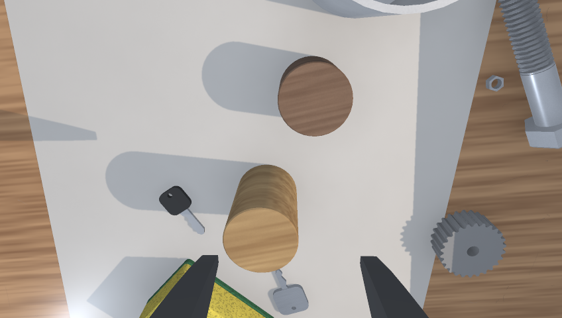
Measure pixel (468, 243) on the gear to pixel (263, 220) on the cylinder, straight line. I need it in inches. 6.6
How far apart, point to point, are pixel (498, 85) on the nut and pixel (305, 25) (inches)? 5.6
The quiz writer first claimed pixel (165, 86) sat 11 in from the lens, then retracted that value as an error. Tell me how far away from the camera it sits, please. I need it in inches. 10.2
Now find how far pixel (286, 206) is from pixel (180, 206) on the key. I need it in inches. 4.2
